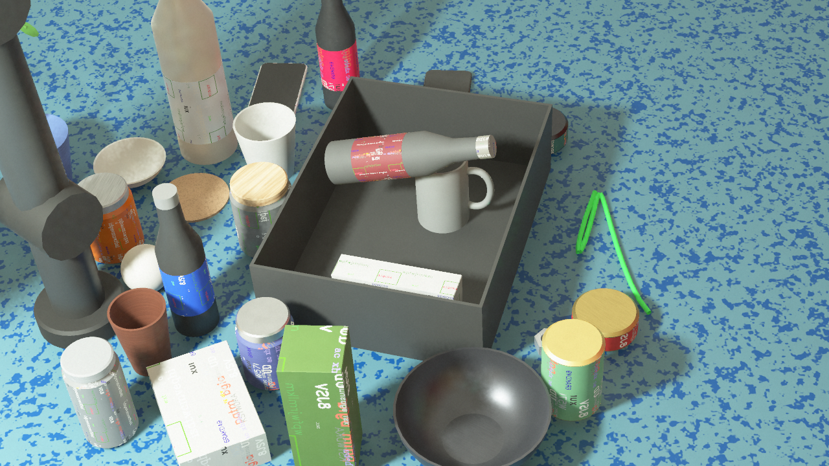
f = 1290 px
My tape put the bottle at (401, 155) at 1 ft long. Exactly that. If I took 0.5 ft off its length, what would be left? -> Going by the figure you gave, it's 0.5 ft.
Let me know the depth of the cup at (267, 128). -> The camera is 8.1 ft from the cup at (267, 128).
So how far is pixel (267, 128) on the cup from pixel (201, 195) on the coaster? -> I get 0.6 ft.
